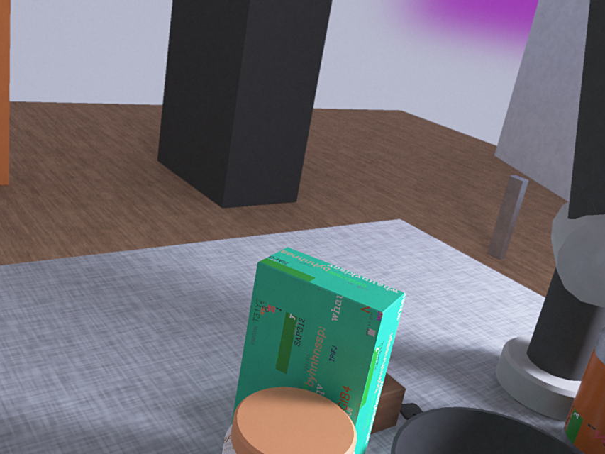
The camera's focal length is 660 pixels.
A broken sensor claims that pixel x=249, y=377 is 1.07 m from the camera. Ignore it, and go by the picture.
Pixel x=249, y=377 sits 0.46 m from the camera.
